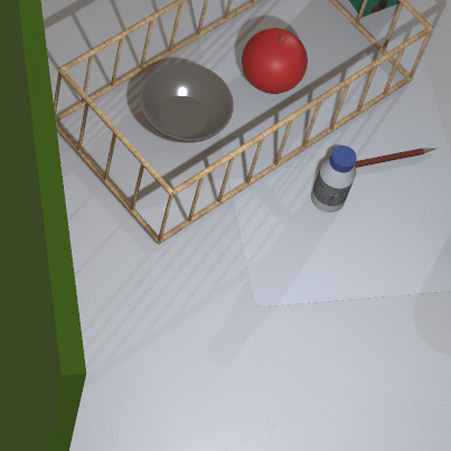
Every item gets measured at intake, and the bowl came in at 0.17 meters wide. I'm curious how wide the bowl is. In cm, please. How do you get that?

Physical size ≈ 17.0 cm (as stated)
No estimate is needed, so the answer is 17.0 cm.
